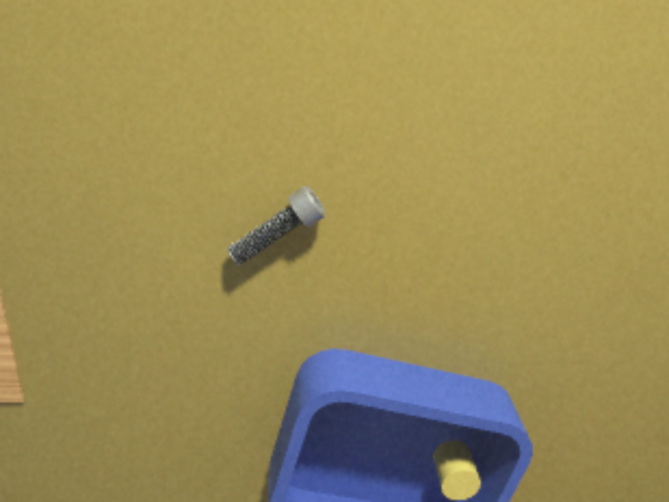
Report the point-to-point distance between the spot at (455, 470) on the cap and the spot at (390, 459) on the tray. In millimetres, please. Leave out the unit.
48
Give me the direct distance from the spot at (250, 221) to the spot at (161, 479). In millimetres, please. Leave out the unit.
184
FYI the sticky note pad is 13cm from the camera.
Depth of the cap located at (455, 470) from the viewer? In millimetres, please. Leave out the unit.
420
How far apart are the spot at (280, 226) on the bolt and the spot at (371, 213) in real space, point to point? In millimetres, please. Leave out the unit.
50
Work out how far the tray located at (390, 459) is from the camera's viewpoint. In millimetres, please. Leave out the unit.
450
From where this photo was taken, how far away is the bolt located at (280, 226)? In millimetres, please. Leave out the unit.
374
